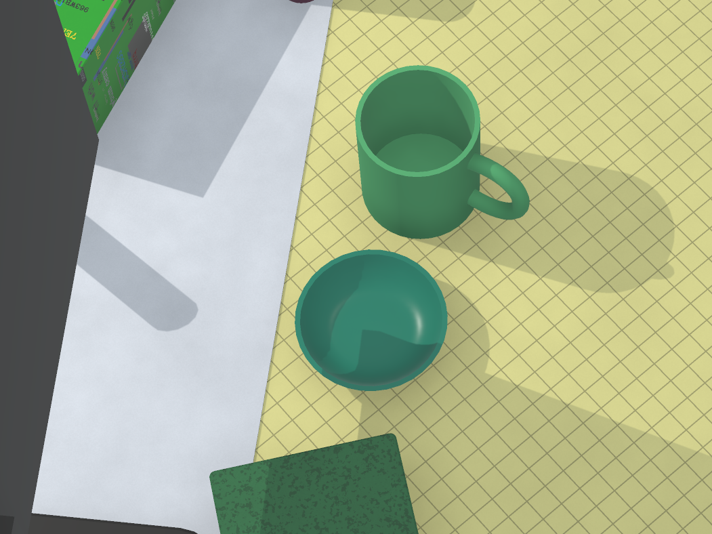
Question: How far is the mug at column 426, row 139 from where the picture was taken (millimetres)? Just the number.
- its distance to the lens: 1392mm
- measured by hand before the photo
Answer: 1392

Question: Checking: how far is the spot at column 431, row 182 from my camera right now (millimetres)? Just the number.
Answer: 1303

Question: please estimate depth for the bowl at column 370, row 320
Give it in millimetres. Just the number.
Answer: 1347

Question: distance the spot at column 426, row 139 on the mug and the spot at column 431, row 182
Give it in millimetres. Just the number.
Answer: 94

